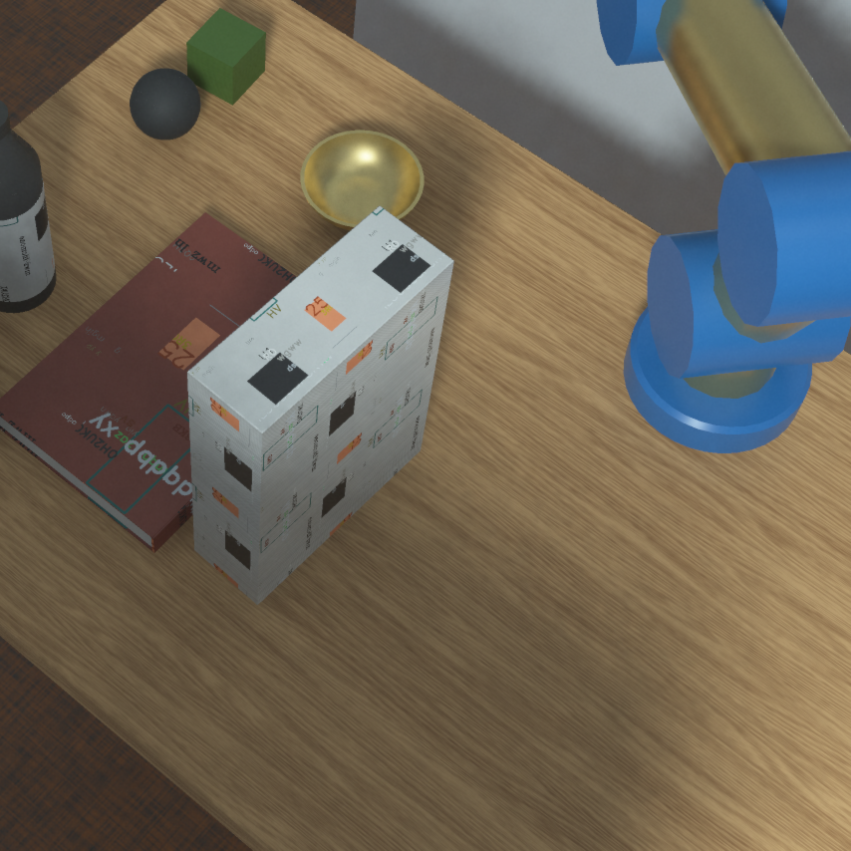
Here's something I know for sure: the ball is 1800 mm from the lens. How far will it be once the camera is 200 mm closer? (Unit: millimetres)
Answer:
1600 mm
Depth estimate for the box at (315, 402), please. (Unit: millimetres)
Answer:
About 1380 mm
